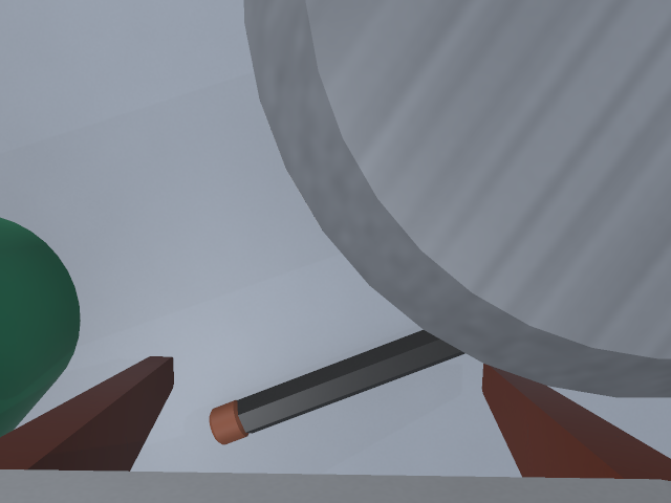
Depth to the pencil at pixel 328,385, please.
Around 165 millimetres.
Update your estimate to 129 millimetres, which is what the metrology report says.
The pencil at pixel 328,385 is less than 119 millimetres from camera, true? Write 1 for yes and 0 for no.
0
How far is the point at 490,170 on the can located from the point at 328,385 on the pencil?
Around 108 millimetres.
